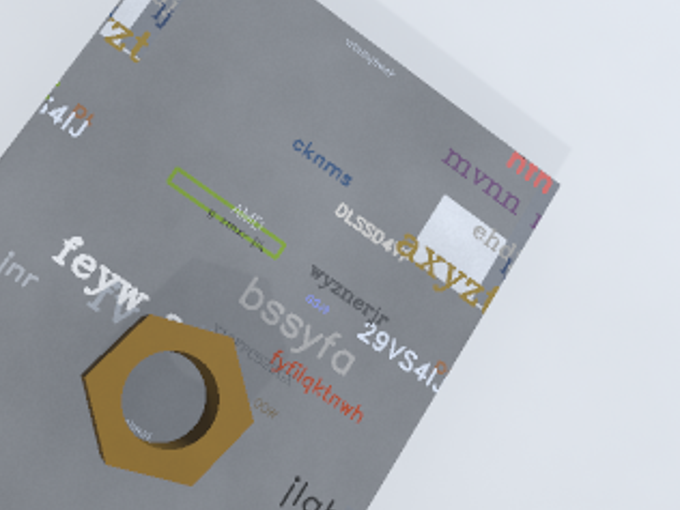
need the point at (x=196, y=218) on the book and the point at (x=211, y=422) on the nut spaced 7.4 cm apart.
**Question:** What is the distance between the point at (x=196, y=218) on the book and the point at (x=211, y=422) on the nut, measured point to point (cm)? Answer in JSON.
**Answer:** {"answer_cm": 5.8}

